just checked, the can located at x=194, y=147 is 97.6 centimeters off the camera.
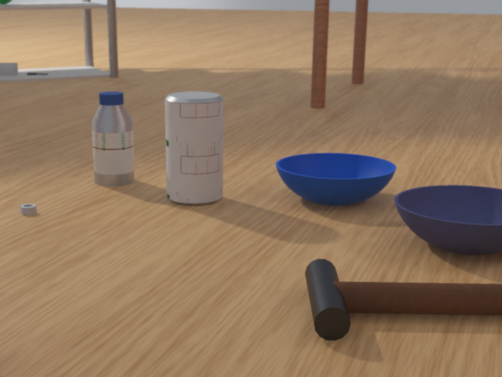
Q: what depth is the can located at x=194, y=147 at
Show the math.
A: Depth = 97.6 cm, as given
So the depth is 97.6 cm.
